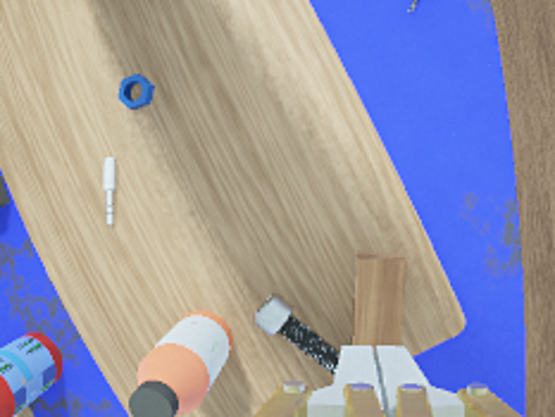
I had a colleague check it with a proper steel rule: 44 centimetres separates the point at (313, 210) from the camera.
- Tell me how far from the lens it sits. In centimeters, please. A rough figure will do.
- 44 centimetres
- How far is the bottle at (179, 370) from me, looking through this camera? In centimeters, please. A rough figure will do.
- about 35 centimetres
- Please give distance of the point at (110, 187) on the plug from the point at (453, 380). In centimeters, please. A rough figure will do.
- about 37 centimetres
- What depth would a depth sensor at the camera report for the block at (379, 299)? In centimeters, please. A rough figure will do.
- about 41 centimetres
